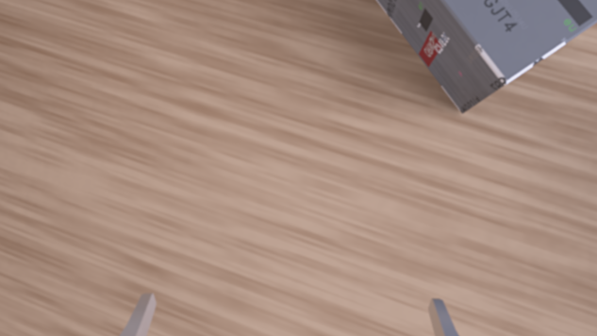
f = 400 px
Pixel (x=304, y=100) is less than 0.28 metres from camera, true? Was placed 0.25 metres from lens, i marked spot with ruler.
yes
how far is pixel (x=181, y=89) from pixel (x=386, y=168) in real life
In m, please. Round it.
0.14 metres
